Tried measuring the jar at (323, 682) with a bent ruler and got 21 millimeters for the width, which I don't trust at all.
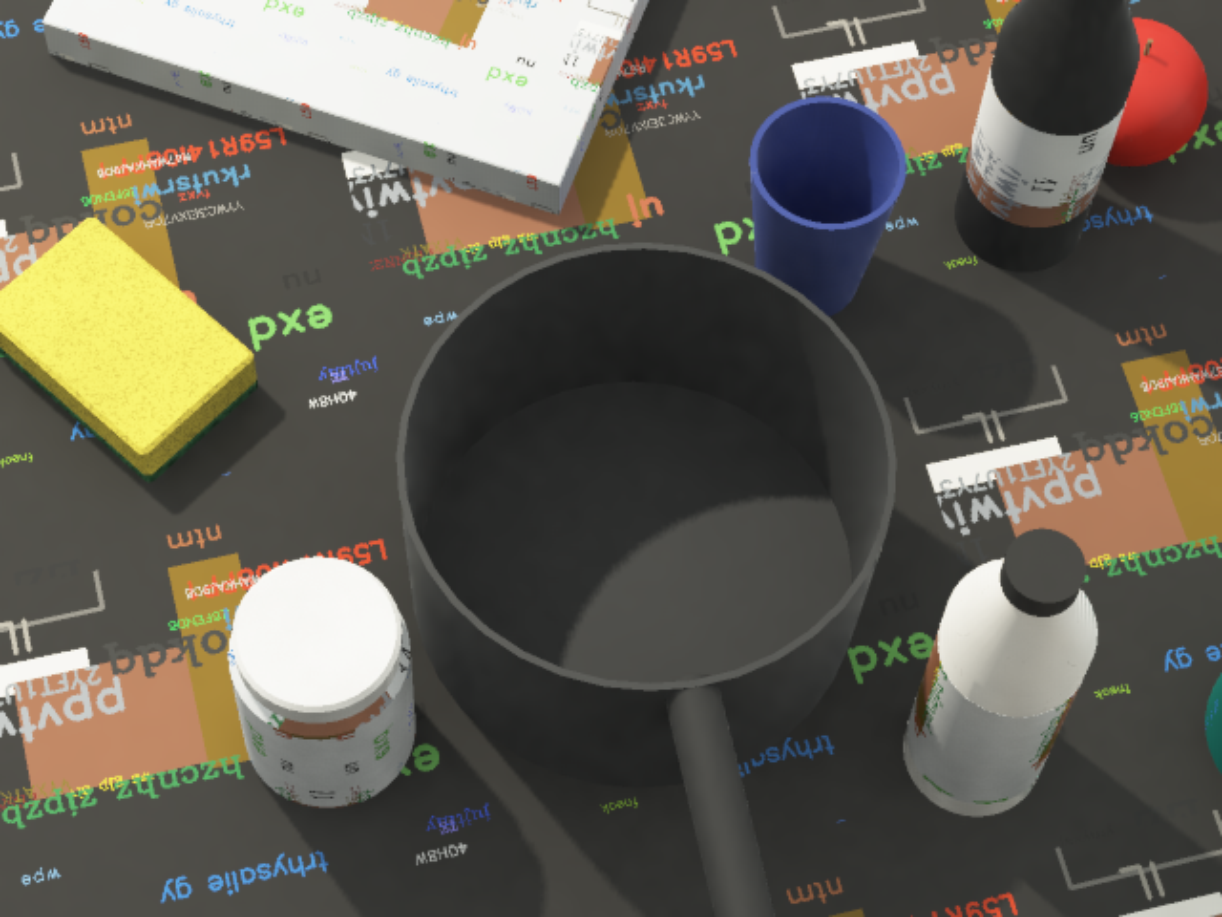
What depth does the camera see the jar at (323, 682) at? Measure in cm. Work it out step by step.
True size ≈ 7.0 cm
Edge pixels: (233, 689), (412, 676)
Size in the image = √((412 - 233)² + (689 - 676)²) = 179 px
Focal length ≈ 2970 px
Depth = focal length · true size / size in the image = 2970 · 7.0 / 179 = 116.1 cm
